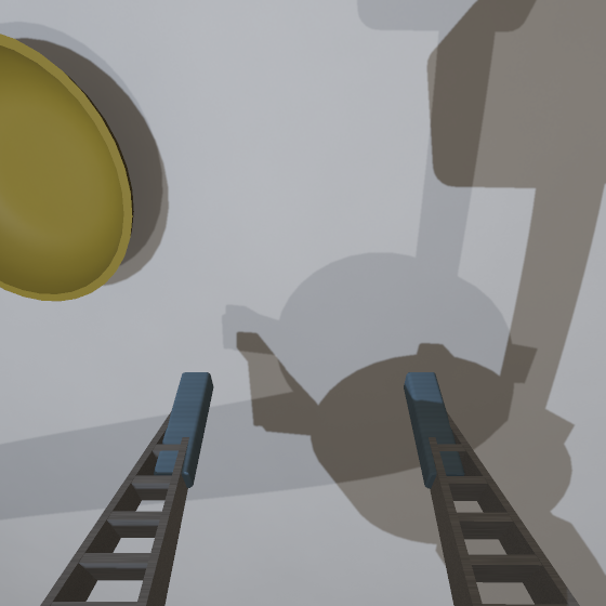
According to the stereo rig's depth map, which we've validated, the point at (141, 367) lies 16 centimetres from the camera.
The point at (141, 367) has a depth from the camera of 16 centimetres.
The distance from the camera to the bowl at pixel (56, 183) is 12.8 centimetres.
